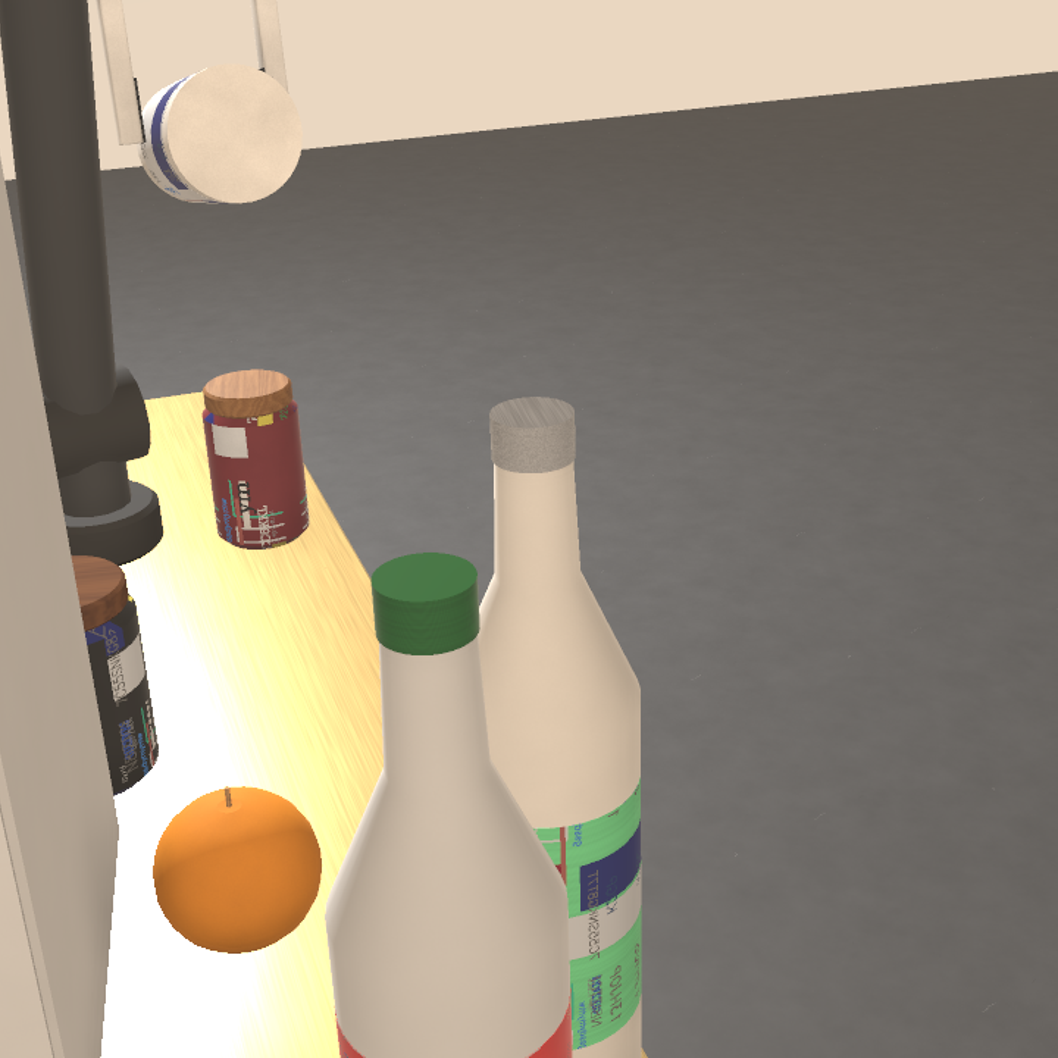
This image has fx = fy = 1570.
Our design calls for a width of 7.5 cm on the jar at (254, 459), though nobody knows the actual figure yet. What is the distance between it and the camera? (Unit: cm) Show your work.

Actual span: about 6.5 cm
Edge pixels: (210, 465), (301, 453)
Span in pixels = sqrt((301 - 210)^2 + (465 - 453)^2) = 92 px
Distance = focal length * actual span / span in pixels = 1570 * 6.5 / 92 = 110.9 cm
